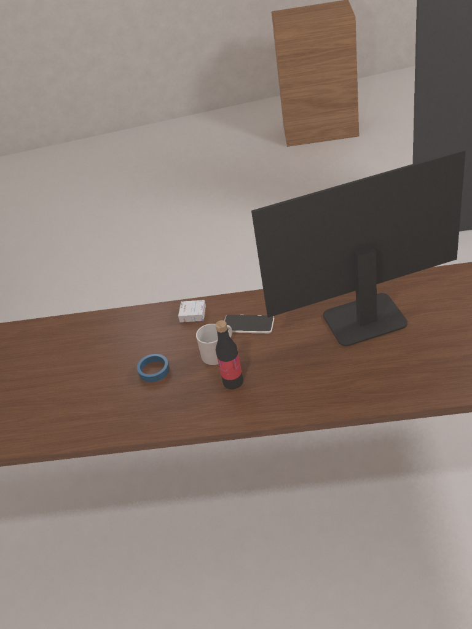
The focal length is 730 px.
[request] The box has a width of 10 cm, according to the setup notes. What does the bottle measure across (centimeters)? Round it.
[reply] 7 cm wide.
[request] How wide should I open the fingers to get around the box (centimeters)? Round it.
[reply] Using the given value, 10 cm.
